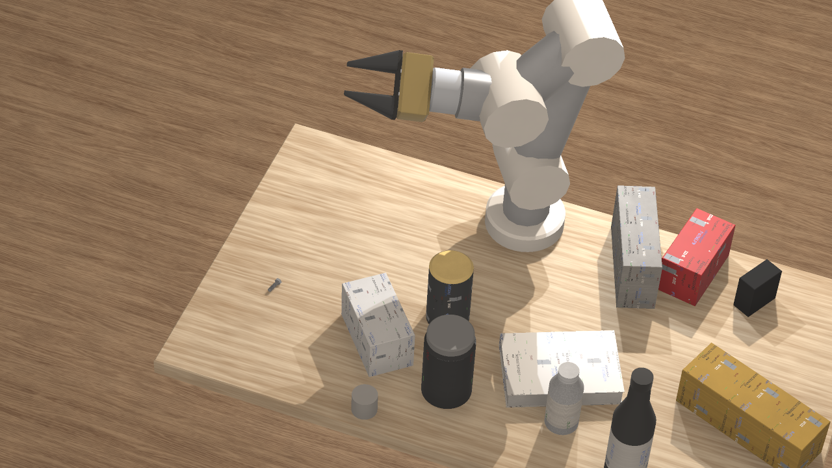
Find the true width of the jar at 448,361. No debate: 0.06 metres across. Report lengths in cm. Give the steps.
Real span ≈ 6.0 cm (from the question)
No estimate is needed, so the answer is 6.0 cm.
